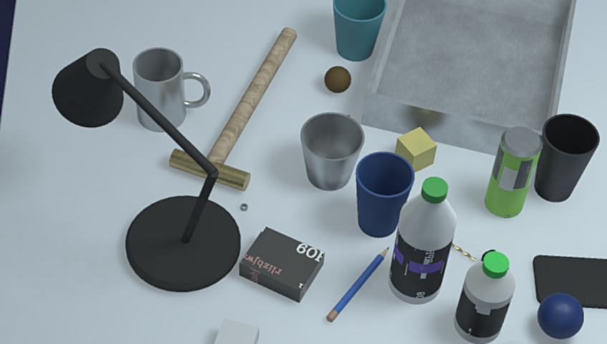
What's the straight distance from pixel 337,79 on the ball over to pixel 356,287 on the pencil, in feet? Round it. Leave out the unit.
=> 1
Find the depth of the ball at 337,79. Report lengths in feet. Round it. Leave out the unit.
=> 5
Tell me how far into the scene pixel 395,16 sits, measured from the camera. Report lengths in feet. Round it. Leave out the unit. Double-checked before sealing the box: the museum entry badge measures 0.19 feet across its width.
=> 5
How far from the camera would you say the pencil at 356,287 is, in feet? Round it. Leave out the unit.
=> 5
